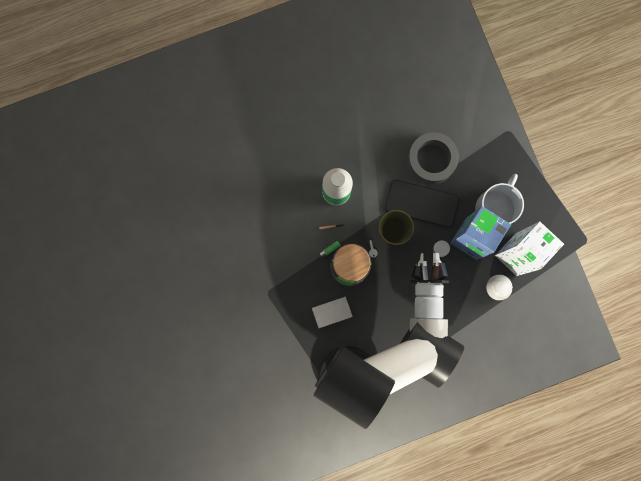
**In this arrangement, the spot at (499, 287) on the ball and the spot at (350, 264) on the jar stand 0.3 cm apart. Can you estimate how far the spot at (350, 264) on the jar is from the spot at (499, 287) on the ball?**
It looks closer to 0.3m, so I'd double-check that 0.3 cm.

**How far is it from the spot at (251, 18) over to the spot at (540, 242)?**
about 0.8m

